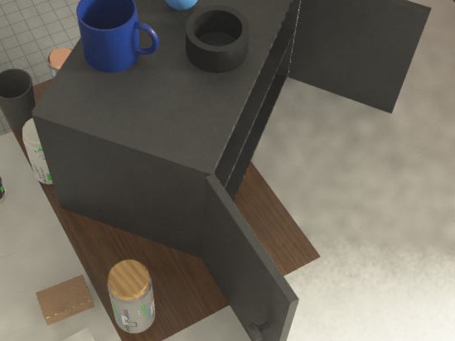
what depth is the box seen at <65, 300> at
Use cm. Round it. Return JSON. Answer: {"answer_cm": 115}
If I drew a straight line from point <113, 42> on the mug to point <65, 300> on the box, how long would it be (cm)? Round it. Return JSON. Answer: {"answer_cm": 42}
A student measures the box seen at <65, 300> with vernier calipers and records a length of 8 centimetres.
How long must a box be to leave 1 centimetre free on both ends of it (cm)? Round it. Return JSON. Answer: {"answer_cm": 10}
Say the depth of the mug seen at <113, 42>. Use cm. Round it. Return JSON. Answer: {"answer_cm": 105}
